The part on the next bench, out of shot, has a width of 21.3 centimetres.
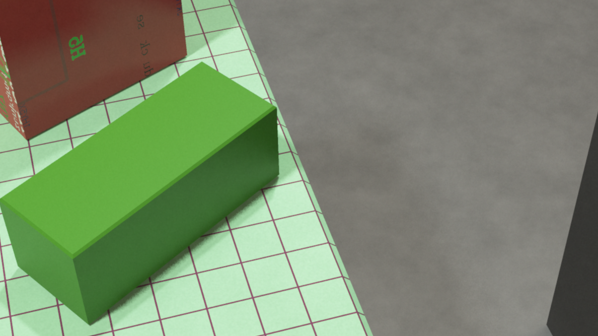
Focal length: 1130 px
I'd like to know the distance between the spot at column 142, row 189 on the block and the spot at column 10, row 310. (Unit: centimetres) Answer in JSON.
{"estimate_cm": 4.8}
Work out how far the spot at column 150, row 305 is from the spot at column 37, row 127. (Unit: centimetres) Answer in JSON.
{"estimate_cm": 7.6}
